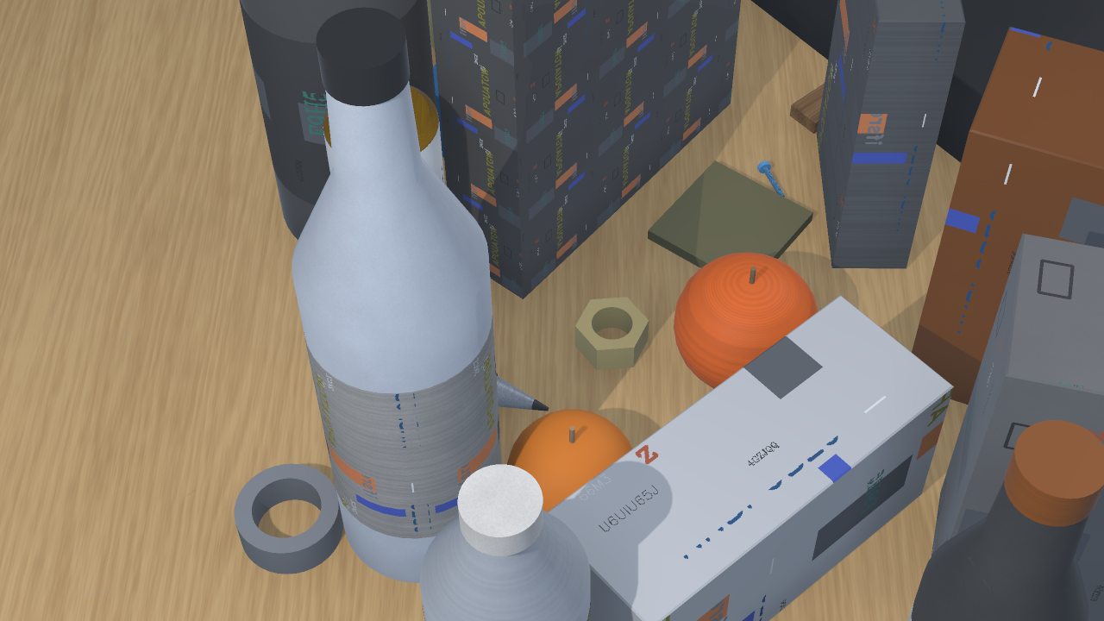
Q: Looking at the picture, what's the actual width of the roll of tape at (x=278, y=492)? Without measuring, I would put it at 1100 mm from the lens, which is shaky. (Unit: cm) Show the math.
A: Distance ≈ 78.1 cm
Opposite edges: (238, 530), (339, 507)
Size in the image = √((339 − 238)² + (530 − 507)²) = 104 px
Focal length ≈ 1710 px
Real size = distance × size in the image / focal length = 78.1 × 104 / 1710 = 4.7 cm
